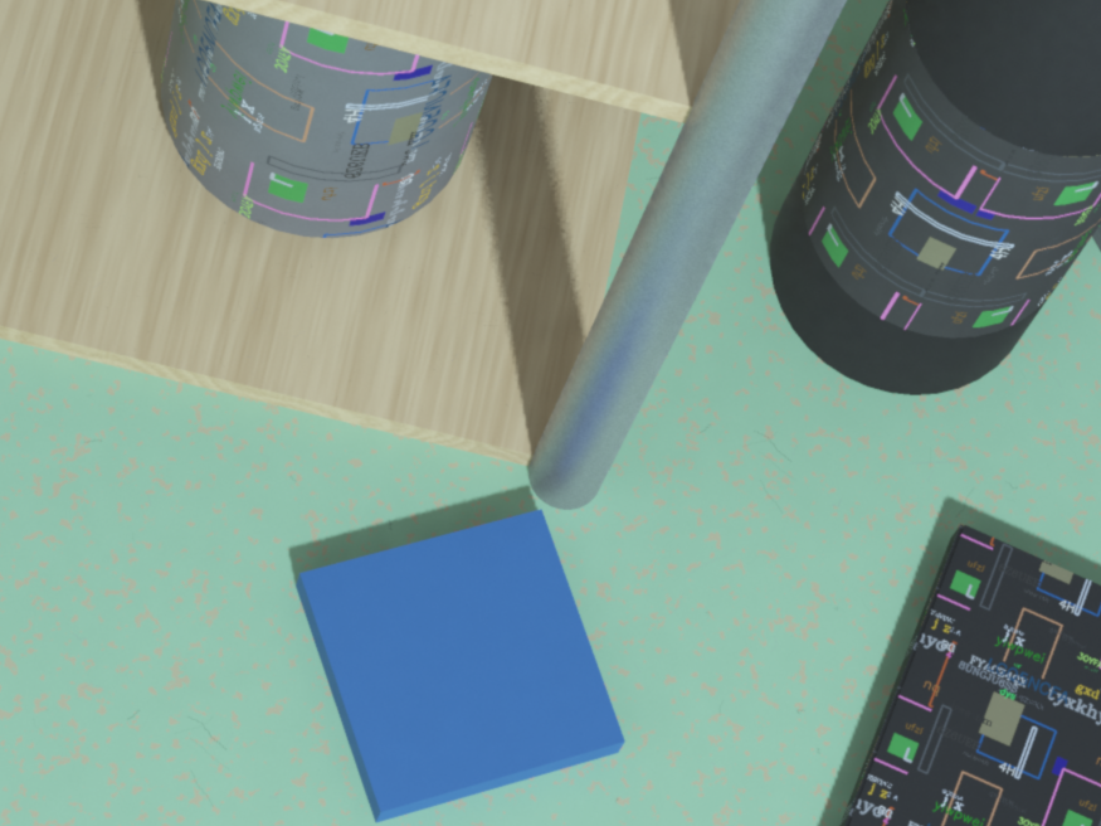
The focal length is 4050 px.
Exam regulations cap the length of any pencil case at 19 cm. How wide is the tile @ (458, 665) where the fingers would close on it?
6.8 cm
